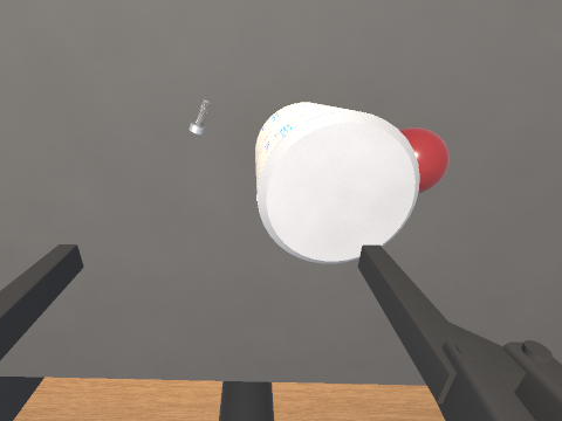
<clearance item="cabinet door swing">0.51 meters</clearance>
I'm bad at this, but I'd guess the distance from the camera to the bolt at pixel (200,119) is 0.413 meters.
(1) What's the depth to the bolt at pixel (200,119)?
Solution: 0.205 meters.
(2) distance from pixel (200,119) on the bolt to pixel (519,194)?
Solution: 0.275 meters.
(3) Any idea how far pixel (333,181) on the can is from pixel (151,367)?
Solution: 0.317 meters.
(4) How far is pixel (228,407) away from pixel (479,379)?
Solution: 0.483 meters.
